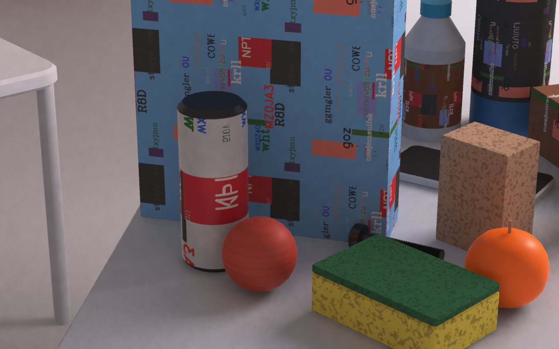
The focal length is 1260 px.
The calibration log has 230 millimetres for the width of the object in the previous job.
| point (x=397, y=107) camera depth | 1008 millimetres |
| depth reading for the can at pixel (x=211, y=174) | 944 millimetres |
